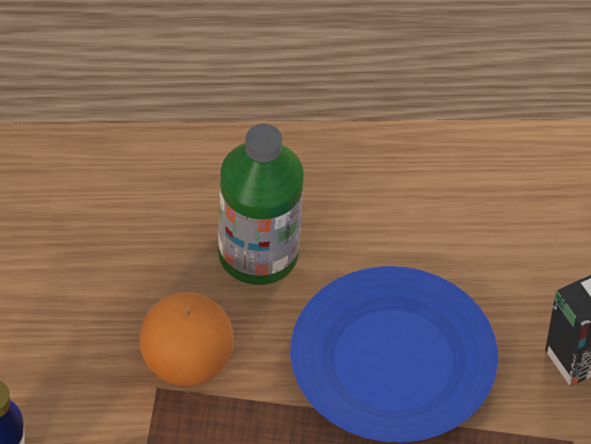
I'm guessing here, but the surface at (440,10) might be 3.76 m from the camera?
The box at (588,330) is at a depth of 2.87 m.
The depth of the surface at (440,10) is 4.23 m.
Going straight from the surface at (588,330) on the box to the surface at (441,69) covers 1.34 m.
